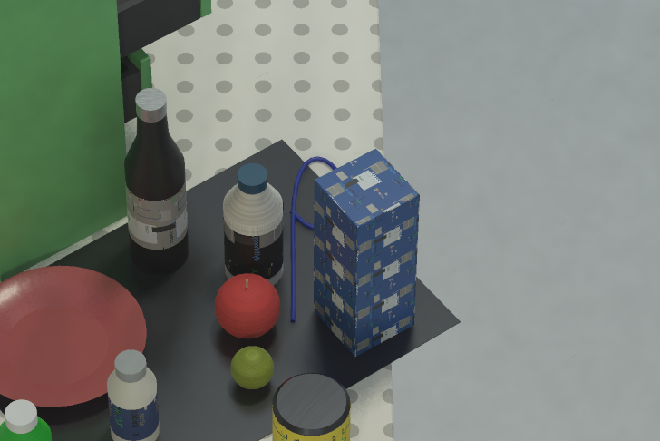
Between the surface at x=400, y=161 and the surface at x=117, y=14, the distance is 1.41 m.
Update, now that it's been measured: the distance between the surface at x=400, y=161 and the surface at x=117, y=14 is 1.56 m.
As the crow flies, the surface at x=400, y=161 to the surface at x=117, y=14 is 1.56 m.
